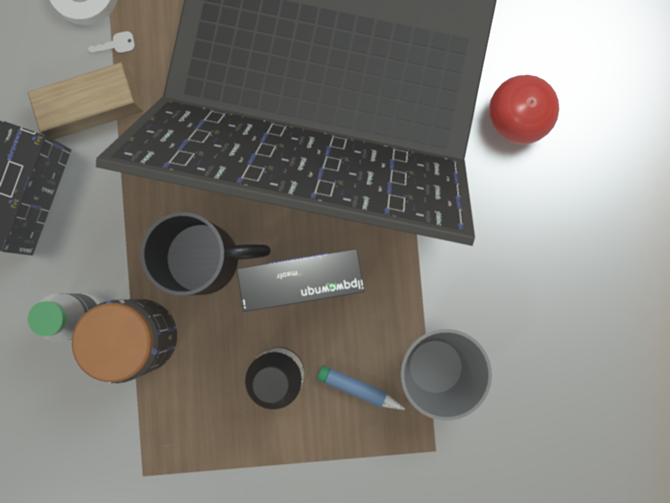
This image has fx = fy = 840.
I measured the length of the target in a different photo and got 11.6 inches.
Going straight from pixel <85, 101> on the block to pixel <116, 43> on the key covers 3.2 inches.
